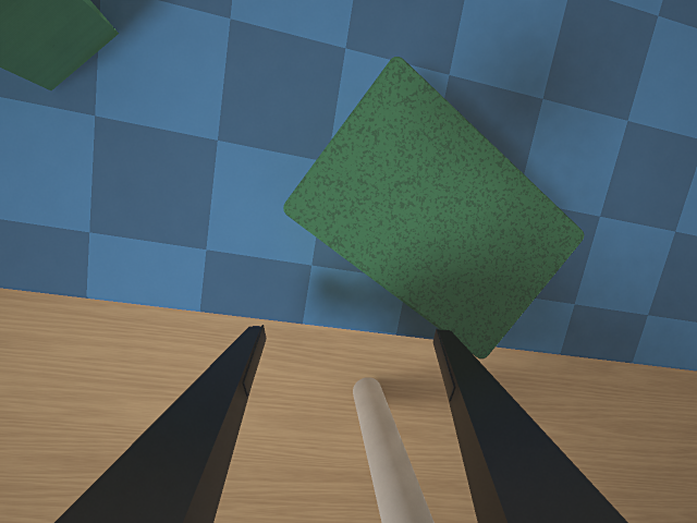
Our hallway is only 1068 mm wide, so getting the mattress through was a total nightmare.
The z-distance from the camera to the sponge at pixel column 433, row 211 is 119 mm.
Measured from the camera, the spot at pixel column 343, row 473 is 975 mm away.
